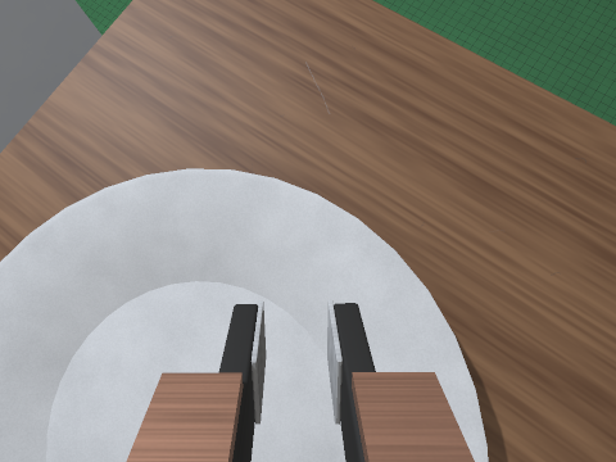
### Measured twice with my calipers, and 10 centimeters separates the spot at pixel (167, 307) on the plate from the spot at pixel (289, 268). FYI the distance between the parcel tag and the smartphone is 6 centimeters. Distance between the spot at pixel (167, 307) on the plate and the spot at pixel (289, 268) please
10 centimeters

